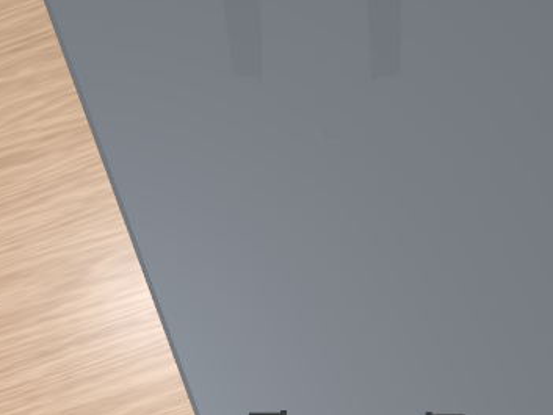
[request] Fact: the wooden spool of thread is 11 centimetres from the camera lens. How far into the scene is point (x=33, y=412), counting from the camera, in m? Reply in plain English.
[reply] That's 1.035 m.
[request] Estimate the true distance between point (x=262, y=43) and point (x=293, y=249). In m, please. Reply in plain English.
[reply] Approximately 0.057 m.
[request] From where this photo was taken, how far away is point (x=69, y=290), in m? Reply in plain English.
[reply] That's 1.015 m.
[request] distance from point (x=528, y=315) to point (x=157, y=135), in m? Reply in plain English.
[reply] About 0.116 m apart.
